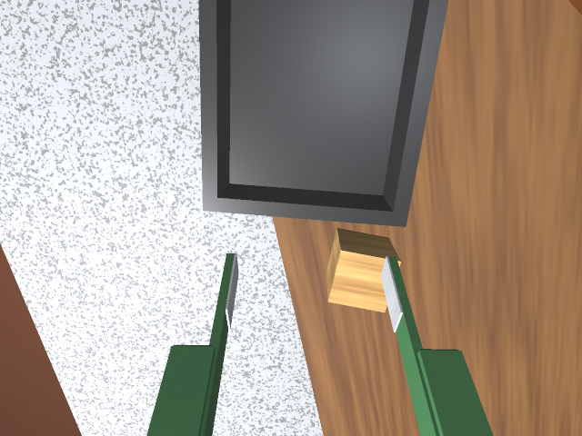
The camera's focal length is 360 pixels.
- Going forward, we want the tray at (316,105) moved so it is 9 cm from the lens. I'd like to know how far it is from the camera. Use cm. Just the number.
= 16
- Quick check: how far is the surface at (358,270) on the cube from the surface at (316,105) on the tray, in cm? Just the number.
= 7
